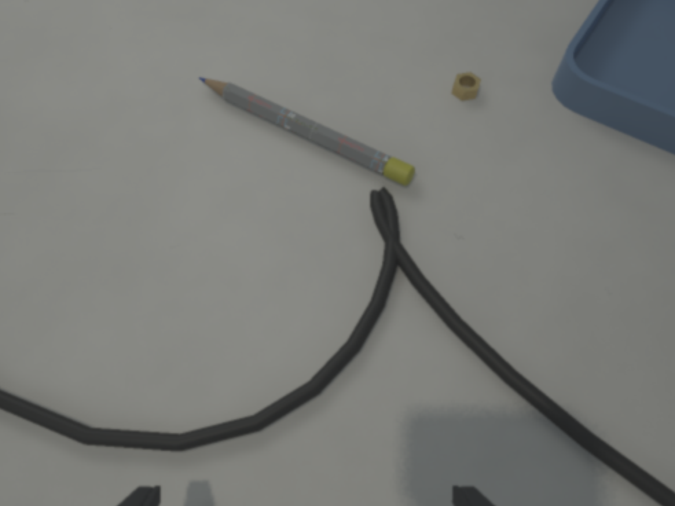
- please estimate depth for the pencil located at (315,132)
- 254 mm
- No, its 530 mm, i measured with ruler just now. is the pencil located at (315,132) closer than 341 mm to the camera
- no
